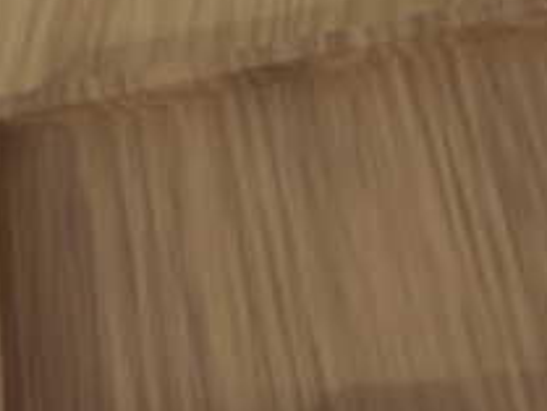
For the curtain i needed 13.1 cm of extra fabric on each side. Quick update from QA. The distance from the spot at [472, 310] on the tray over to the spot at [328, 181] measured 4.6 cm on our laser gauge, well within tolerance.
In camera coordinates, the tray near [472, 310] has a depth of 17.5 cm.
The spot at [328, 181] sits 19.3 cm from the camera.
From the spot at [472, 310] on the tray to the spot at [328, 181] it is 4.6 cm.
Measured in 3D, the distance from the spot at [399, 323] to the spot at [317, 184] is 3.9 cm.
